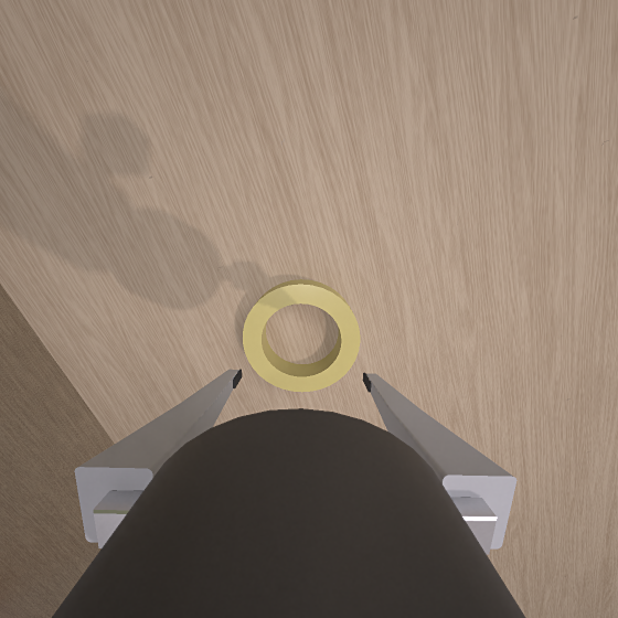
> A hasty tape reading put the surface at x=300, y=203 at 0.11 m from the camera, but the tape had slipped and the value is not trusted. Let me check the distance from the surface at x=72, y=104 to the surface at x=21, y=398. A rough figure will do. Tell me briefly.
The distance is about 1.68 m.
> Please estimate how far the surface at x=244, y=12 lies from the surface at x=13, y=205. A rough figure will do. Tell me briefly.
Roughly 0.25 m.
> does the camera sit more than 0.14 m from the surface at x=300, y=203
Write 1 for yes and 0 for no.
1
